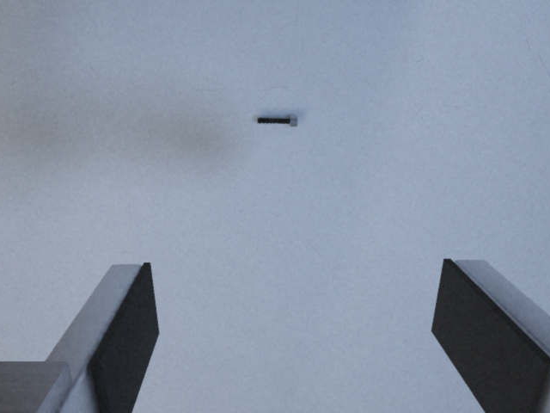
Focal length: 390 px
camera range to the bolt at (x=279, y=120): 21 centimetres.
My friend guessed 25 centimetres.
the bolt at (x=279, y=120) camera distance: 21 centimetres.
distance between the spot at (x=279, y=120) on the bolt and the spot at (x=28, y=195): 18 centimetres.
